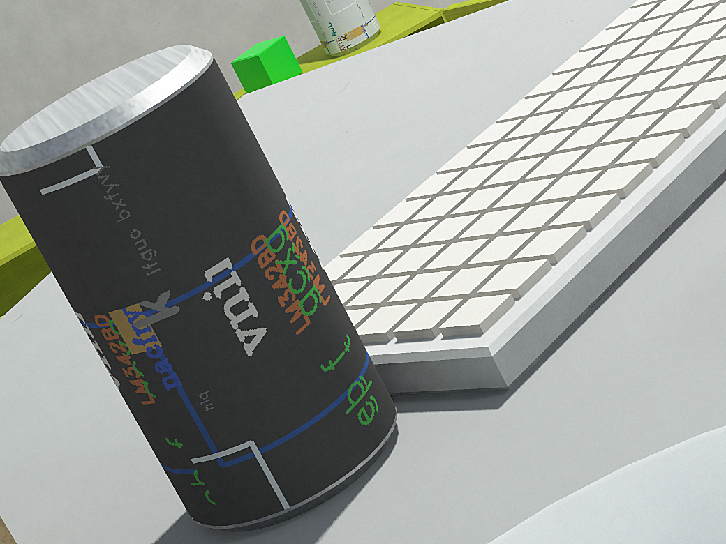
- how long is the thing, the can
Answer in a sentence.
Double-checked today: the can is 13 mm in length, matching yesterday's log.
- I think there's been a mix-up: it looks like 13.2 centimeters, not 13 mm.
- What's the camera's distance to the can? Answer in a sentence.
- Its depth is about 49.2 centimeters.
